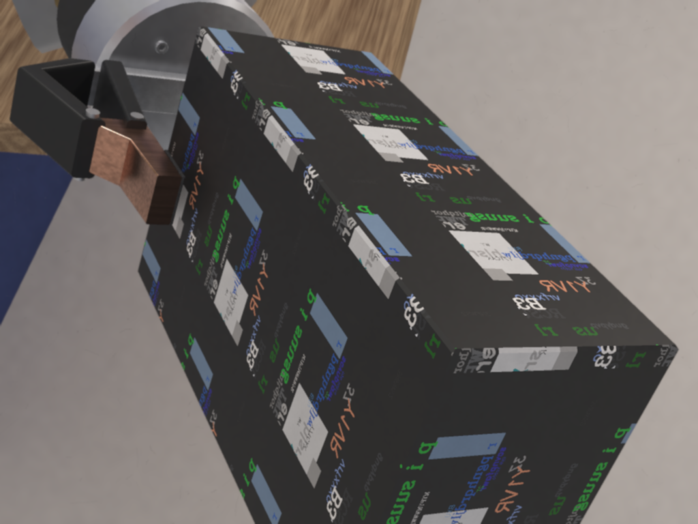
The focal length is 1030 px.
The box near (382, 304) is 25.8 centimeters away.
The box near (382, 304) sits 25.8 centimeters from the camera.
